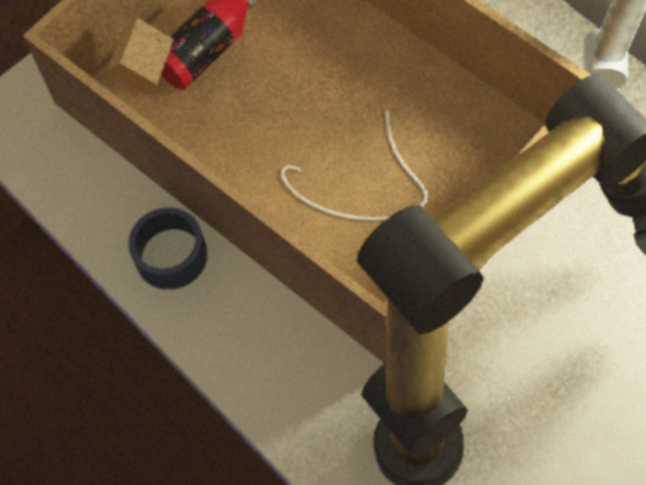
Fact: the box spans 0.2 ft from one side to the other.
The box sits 6.4 ft from the camera.
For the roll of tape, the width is 0.3 ft.
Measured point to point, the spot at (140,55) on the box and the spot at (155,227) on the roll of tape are 0.7 ft apart.
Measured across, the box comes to 0.2 ft.
